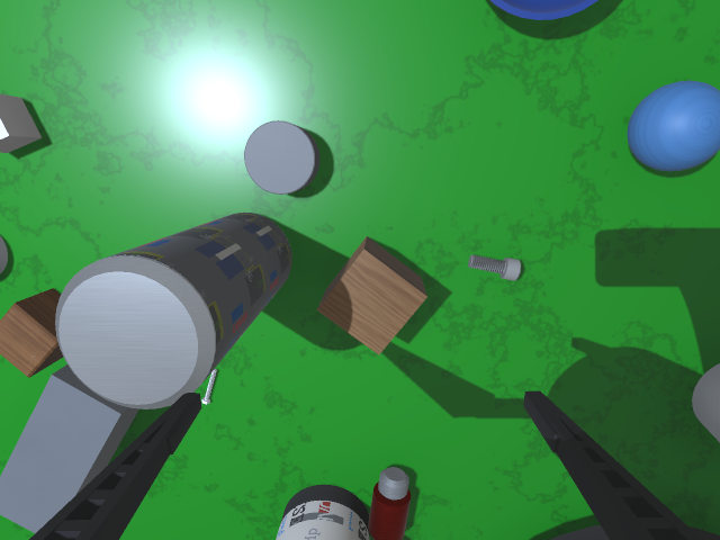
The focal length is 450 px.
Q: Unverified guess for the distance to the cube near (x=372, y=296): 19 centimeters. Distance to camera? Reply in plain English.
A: The cube near (x=372, y=296) has a depth from the camera of 23 centimeters.
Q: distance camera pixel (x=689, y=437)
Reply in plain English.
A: The range from the camera to pixel (x=689, y=437) is 29 centimeters.
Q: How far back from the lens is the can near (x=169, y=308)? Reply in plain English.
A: The depth of the can near (x=169, y=308) is 14 centimeters.
